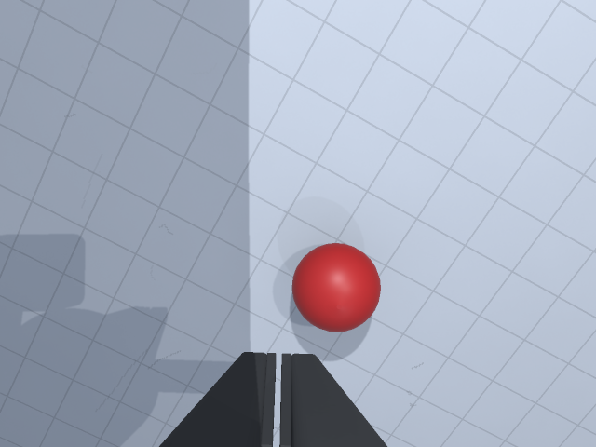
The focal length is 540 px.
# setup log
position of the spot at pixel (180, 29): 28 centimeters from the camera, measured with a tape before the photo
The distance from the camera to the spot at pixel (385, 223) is 31.2 centimeters.
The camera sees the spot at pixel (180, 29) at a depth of 28 centimeters.
